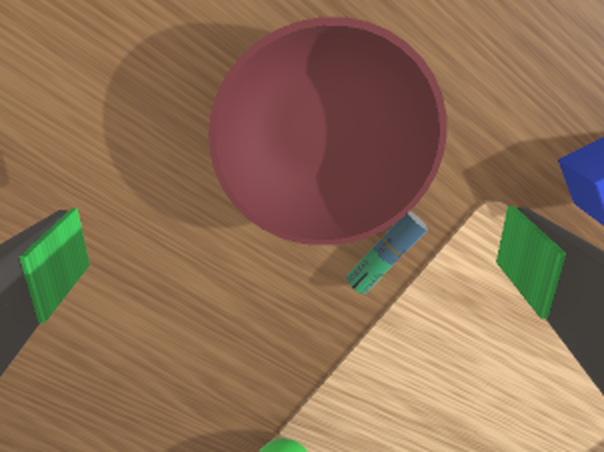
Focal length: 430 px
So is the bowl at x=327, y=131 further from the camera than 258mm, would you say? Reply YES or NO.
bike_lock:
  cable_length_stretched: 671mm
NO
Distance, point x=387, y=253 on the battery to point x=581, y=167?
99mm
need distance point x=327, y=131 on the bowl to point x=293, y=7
57mm
